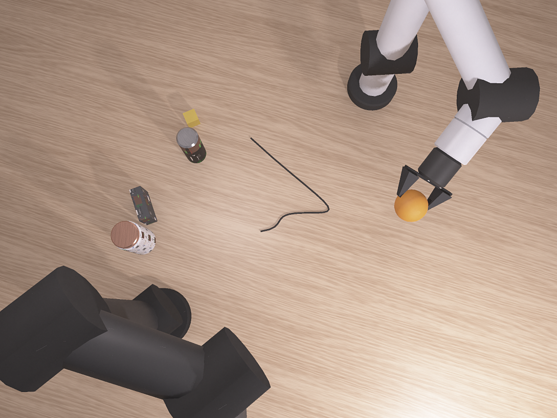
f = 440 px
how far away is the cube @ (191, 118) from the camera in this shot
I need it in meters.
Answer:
1.158
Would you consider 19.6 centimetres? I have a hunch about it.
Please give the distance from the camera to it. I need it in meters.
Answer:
1.158
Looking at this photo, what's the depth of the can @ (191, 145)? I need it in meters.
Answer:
1.04
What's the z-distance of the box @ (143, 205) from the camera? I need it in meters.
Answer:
1.078
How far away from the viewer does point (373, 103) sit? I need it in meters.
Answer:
1.168
